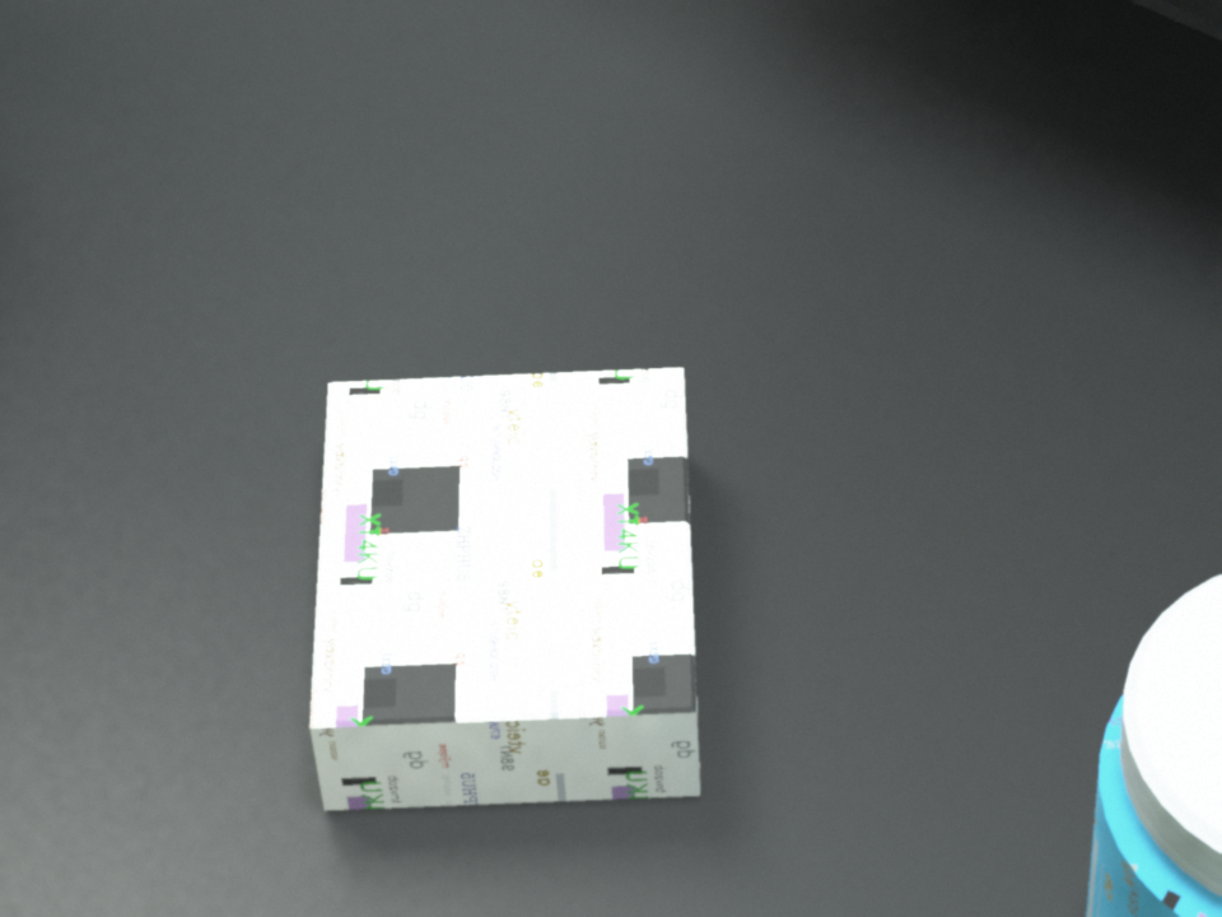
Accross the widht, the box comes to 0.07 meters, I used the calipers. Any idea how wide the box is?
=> 0.07 meters
